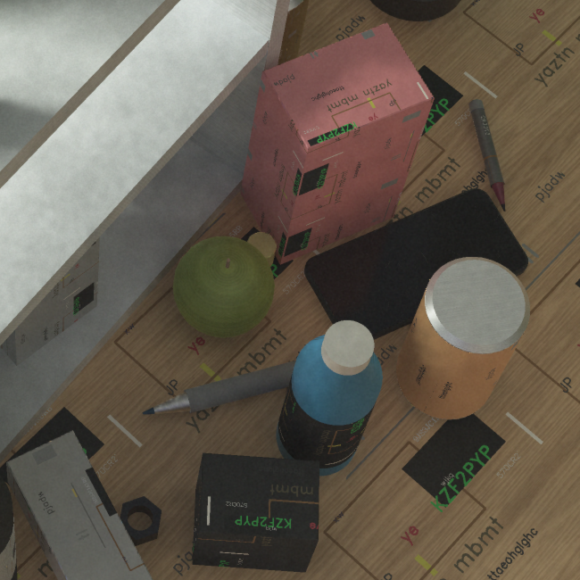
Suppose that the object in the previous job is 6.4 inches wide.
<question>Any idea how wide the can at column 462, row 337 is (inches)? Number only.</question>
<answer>2.5</answer>
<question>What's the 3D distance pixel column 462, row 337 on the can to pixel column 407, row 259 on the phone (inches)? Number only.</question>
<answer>6.2</answer>
